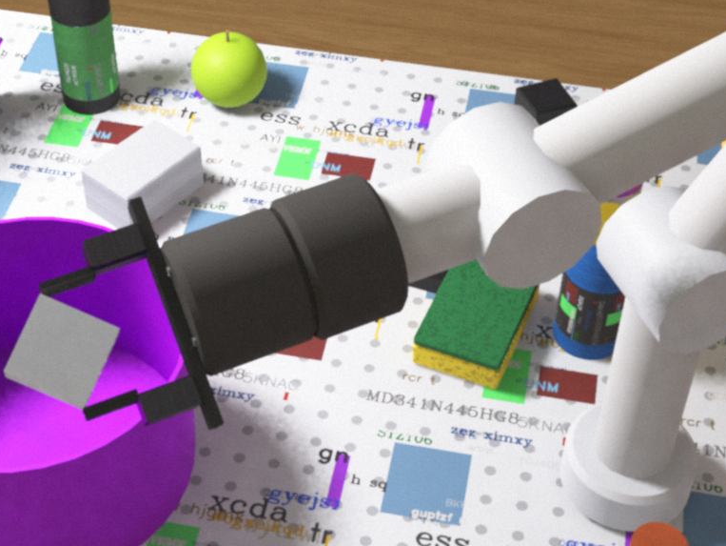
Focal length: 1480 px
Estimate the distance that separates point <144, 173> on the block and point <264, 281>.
442 millimetres.
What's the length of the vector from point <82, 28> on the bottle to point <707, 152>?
495 millimetres.
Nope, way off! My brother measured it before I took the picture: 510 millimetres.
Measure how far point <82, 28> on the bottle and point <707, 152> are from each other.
510 millimetres.
